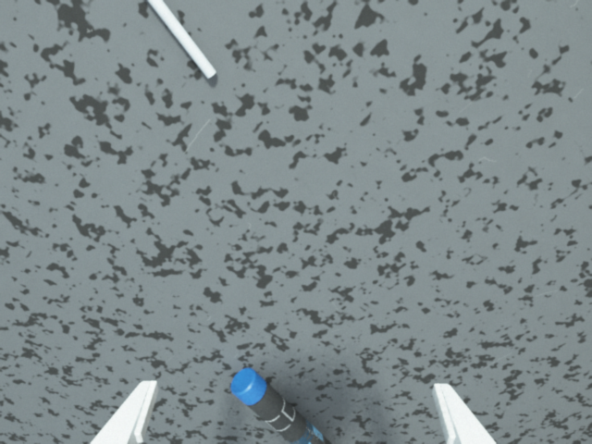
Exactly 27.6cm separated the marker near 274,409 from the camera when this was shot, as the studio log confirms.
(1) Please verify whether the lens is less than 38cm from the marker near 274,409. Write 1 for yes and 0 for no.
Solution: 1
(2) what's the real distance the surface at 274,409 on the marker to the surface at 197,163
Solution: 16.2cm
